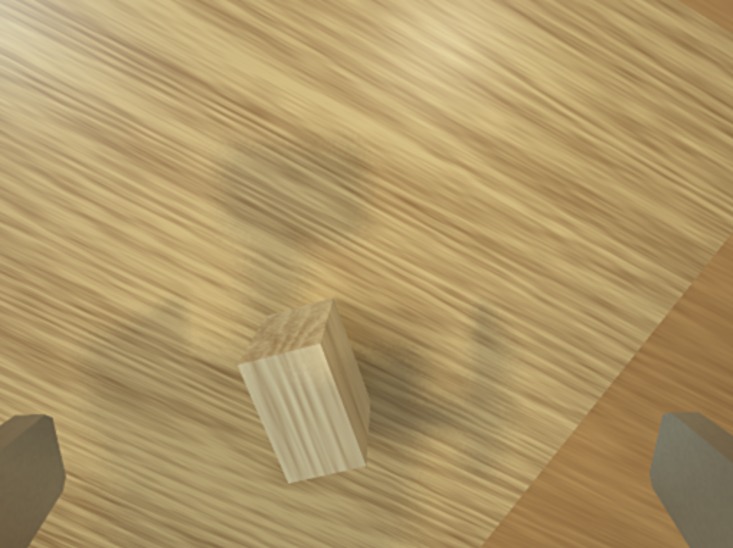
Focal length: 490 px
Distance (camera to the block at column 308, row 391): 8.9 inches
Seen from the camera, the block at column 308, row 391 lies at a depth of 8.9 inches.
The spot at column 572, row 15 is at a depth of 8.5 inches.
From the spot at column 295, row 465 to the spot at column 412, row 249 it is 4.7 inches.
